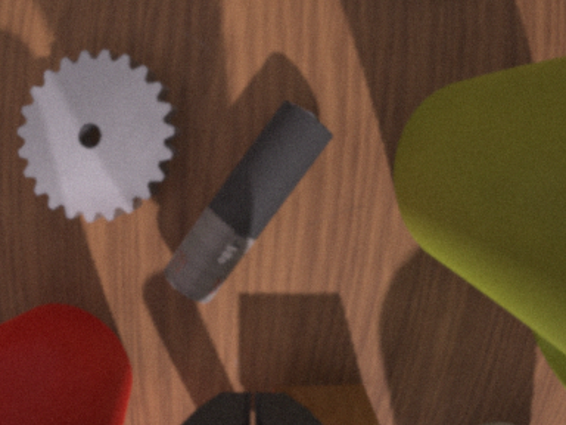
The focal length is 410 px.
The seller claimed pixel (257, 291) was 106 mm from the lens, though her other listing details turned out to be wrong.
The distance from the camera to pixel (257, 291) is 140 mm.
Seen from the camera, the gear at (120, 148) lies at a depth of 119 mm.
